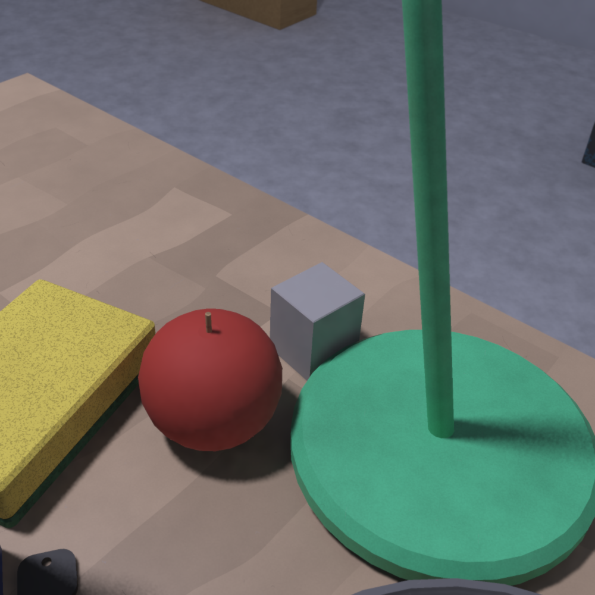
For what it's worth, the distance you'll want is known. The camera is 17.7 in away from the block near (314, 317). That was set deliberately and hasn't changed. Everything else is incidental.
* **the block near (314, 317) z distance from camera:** 17.7 in
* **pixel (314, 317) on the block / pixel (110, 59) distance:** 119.3 in
